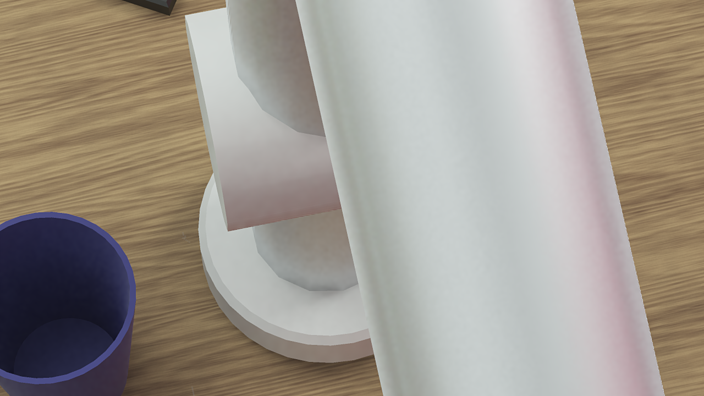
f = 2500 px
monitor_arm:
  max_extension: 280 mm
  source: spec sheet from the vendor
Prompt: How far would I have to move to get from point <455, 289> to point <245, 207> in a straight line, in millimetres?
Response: Measured point to point, point <455, 289> and point <245, 207> are 473 mm apart.

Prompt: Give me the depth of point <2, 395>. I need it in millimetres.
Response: The z-distance from the camera to point <2, 395> is 1321 mm.

